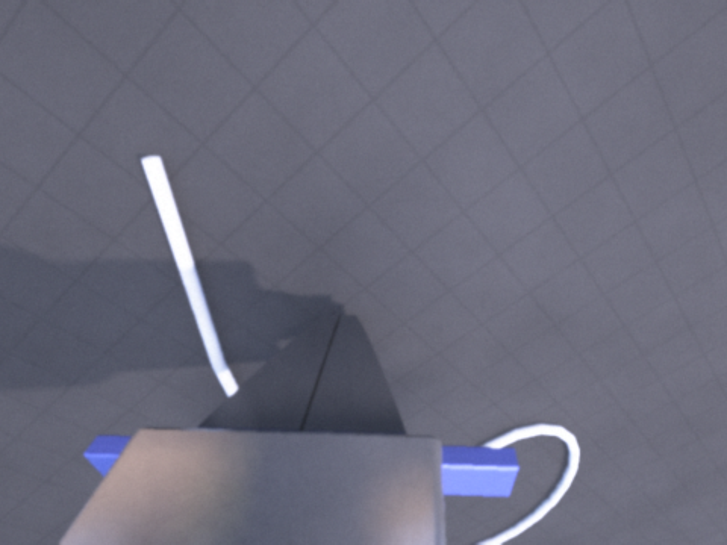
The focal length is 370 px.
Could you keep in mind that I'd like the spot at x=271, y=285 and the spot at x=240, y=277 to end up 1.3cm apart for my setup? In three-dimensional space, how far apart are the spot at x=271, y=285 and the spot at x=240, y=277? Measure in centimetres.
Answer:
1.1cm.
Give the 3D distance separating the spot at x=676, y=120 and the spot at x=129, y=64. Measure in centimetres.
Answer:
16.7cm.
